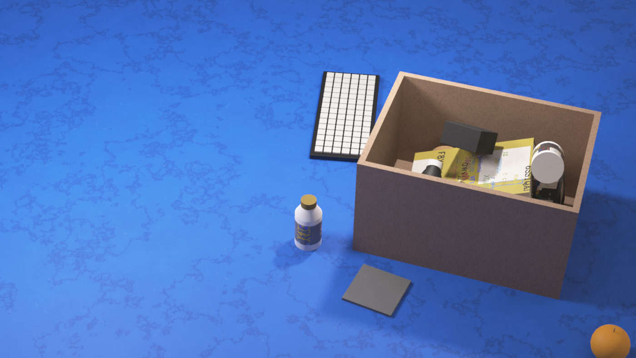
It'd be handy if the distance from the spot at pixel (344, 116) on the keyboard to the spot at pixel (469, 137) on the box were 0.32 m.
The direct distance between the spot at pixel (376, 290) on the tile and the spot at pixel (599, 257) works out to 0.45 m.
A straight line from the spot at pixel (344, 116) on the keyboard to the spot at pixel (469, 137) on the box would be 0.43 m long.
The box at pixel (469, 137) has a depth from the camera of 2.13 m.
